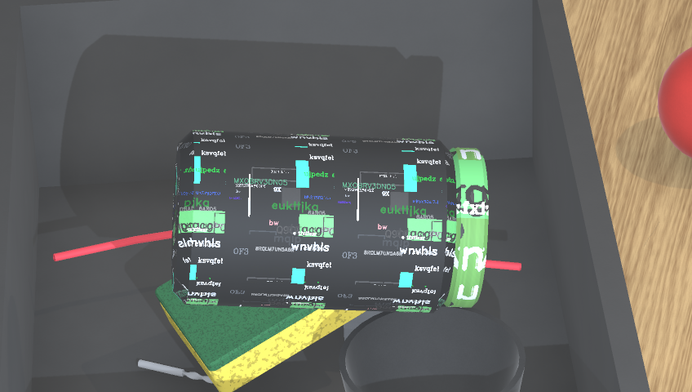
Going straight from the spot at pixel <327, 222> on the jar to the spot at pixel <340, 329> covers 0.6 ft.
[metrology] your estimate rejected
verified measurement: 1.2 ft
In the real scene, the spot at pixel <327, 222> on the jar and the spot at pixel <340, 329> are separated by 1.2 ft, point to point.
